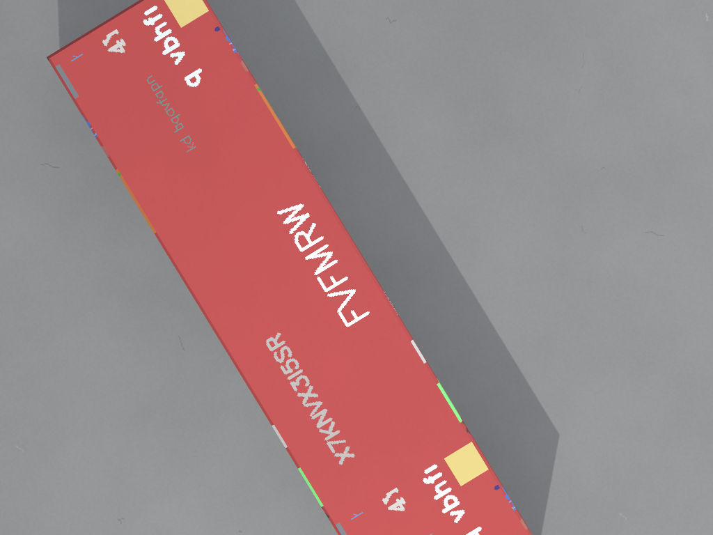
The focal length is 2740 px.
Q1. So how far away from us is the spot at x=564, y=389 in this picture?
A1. ~813 mm.

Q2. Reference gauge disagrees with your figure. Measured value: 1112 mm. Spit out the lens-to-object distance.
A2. 1112 mm.

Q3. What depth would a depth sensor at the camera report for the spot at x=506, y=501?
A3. ~1063 mm.

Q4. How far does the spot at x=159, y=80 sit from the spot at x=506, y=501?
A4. ~211 mm.

